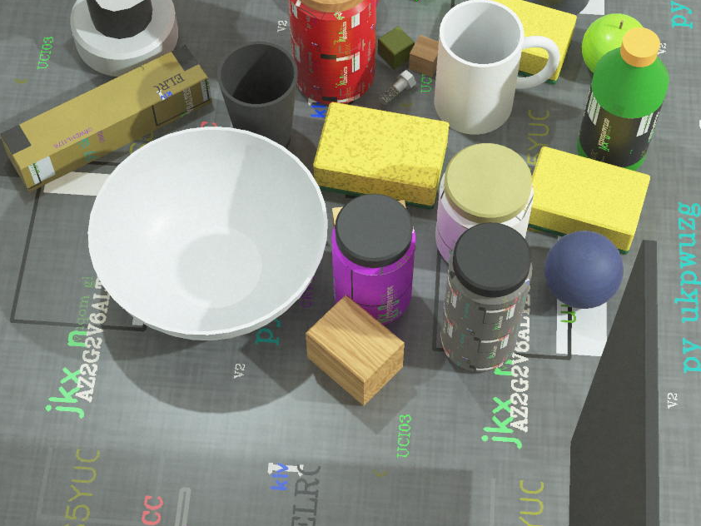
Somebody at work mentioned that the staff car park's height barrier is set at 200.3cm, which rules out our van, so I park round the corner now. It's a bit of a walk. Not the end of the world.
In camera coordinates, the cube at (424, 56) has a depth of 132cm.
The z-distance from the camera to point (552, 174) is 124.2cm.
